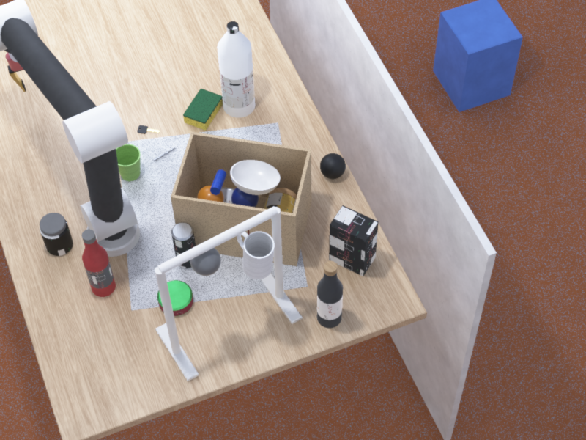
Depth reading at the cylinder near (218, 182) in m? Its depth is about 2.78 metres.
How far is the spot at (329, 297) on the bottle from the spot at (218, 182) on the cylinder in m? Straight line: 0.41 metres.
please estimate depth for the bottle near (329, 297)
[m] 2.63 metres.
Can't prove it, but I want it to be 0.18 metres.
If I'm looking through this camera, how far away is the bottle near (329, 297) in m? About 2.63 metres.
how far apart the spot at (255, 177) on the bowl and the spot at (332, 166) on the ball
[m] Approximately 0.23 metres.
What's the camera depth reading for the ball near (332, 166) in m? Depth: 2.95 metres.
